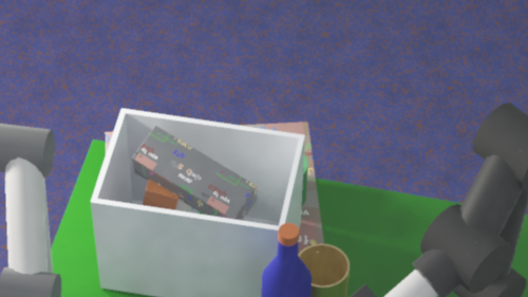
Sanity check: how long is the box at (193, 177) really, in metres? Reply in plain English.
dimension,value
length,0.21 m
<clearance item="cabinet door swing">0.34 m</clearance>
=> Based on your figure, 0.21 m.
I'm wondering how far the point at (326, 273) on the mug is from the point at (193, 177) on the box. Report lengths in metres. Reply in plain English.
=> I get 0.31 m.
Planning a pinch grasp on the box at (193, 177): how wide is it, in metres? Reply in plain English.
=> 0.08 m wide.
